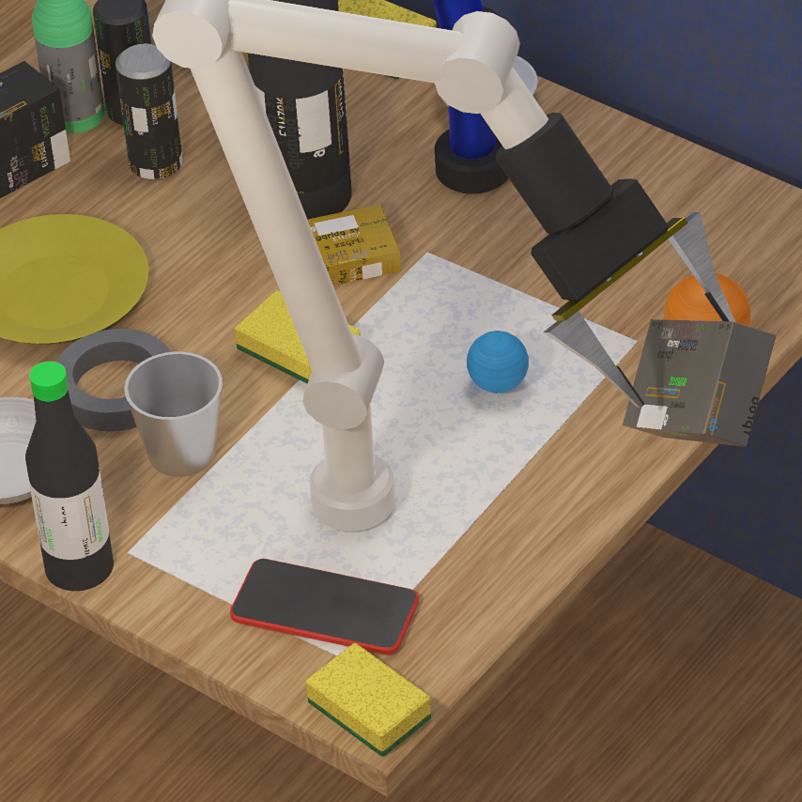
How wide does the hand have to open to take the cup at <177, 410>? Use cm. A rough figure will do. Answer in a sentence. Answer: My estimate is 8 cm.
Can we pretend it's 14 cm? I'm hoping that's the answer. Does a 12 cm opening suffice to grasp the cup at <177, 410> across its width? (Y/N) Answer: Y
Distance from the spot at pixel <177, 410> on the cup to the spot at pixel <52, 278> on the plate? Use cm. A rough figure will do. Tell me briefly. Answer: Roughly 25 cm in a straight line.
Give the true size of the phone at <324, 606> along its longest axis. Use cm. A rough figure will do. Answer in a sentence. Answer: It measures roughly 15 cm.
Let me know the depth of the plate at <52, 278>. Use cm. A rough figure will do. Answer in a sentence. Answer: I'd say 315 cm.
